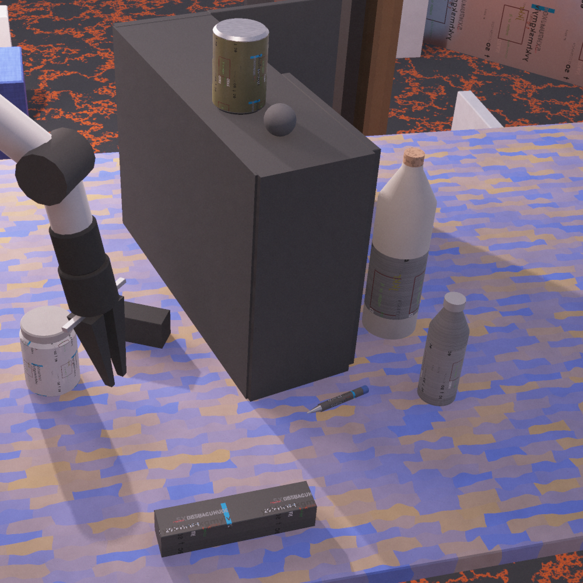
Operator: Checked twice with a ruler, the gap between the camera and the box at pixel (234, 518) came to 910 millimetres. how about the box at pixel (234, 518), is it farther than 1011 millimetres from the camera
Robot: no
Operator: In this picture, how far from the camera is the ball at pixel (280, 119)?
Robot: ~959 millimetres
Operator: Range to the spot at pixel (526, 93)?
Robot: ~3381 millimetres
